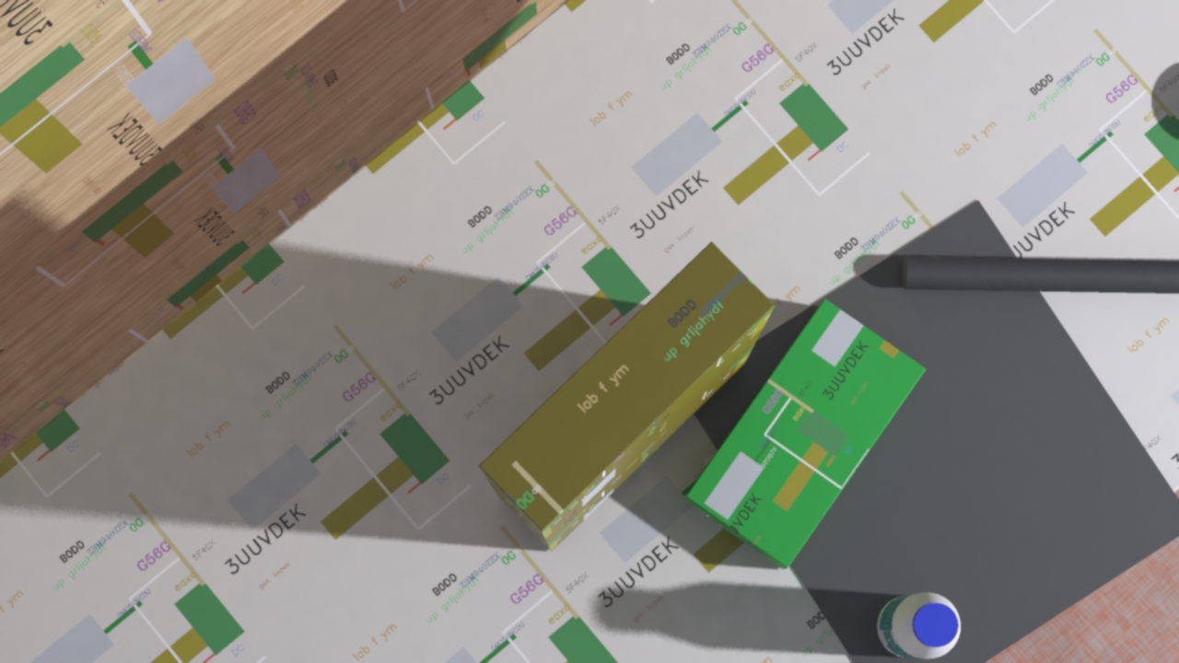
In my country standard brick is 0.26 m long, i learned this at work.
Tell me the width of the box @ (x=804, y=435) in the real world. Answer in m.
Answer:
0.09 m
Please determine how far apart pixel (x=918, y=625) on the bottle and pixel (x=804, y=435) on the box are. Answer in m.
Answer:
0.19 m
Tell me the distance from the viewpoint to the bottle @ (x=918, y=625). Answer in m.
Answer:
1.57 m
